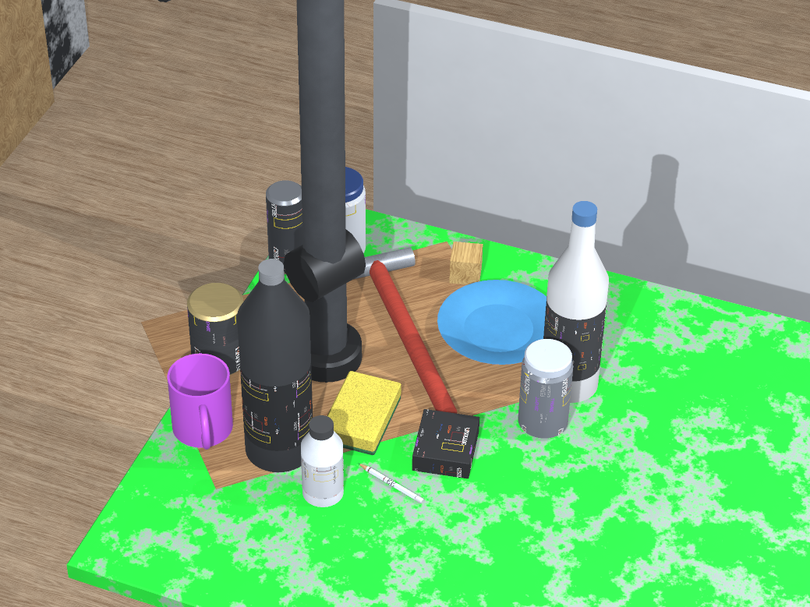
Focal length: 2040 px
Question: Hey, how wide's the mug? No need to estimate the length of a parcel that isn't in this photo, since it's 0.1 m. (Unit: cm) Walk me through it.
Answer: Depth ≈ 258.3 cm
Opposite edges: (170, 403), (231, 399)
Apparent span = √((231 − 170)² + (403 − 399)²) = 61 px
True span = depth × apparent span / focal length = 258.3 × 61 / 2040 = 7.7 cm
